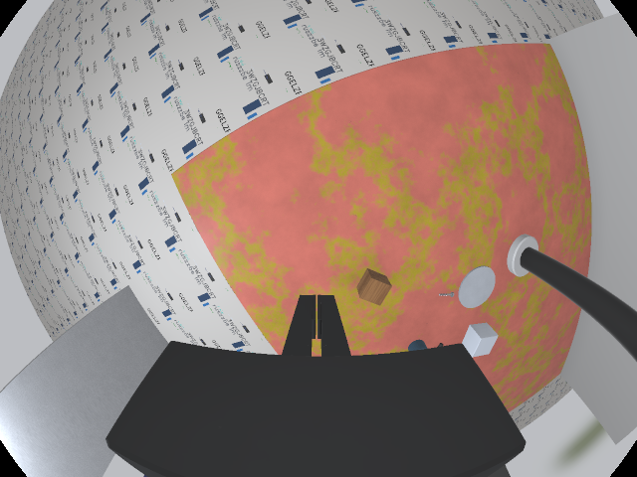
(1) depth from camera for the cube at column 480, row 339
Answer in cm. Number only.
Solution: 36.8
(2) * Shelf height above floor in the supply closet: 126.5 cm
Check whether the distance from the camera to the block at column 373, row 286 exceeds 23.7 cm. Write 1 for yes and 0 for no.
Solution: 1
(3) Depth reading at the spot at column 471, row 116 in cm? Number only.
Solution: 30.3
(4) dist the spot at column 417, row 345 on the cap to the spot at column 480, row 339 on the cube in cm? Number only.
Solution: 13.7
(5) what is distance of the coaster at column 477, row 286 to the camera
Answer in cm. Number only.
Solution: 38.6
